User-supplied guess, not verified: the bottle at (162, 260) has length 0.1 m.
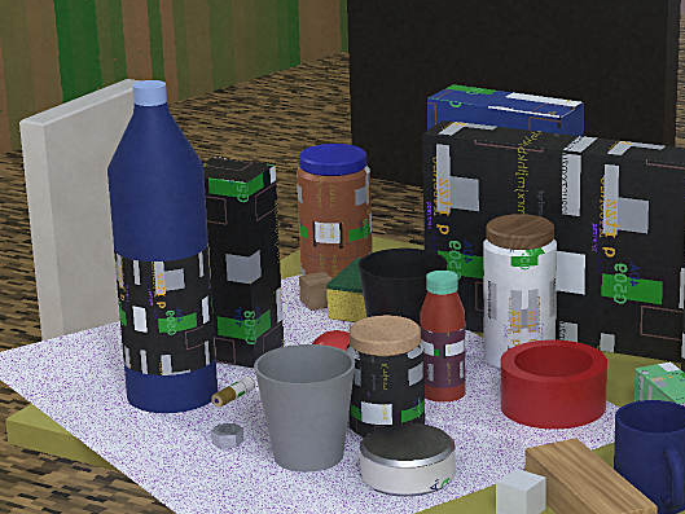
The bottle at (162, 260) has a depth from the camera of 1.78 m.
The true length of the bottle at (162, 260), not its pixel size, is 0.32 m.
